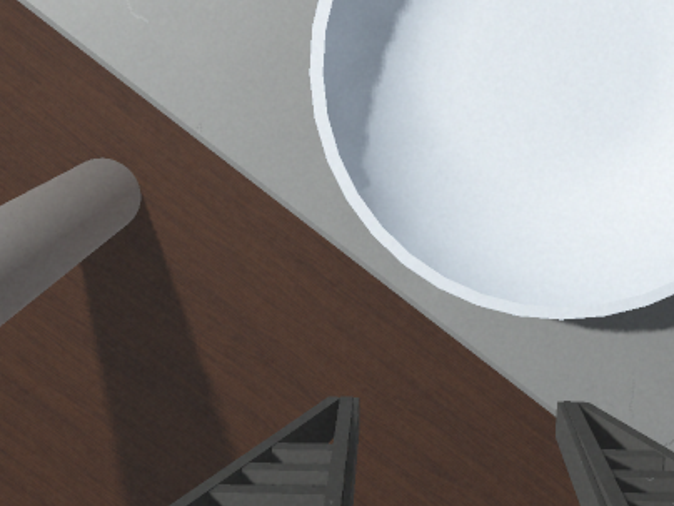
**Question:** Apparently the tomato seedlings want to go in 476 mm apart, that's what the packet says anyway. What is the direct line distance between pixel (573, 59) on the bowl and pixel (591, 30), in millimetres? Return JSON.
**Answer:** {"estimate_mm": 8}

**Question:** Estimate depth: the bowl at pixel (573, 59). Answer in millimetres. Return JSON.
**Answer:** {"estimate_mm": 237}

